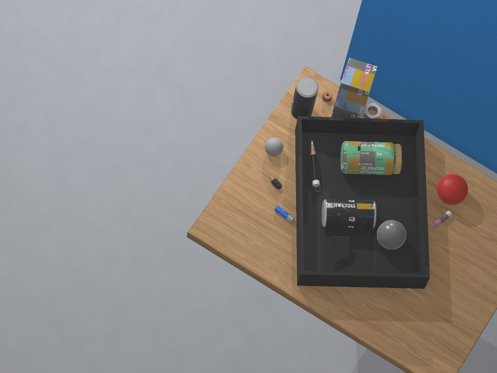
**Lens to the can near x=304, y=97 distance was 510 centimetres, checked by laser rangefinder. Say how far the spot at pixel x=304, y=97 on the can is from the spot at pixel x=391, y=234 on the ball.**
43 centimetres

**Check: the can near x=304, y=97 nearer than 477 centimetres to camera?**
nope

